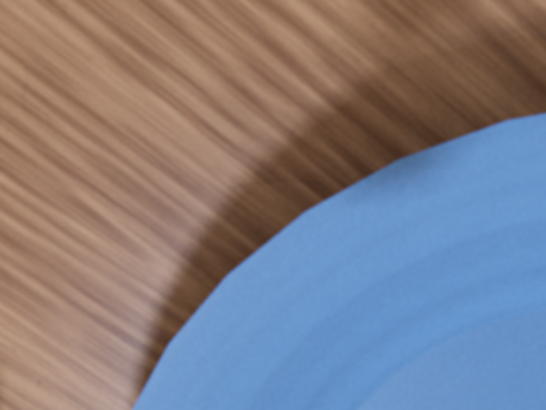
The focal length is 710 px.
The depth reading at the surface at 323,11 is 15 cm.
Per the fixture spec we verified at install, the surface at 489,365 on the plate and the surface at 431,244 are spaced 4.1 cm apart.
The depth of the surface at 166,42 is 15.5 cm.
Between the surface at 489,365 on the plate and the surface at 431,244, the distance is 4.1 cm.
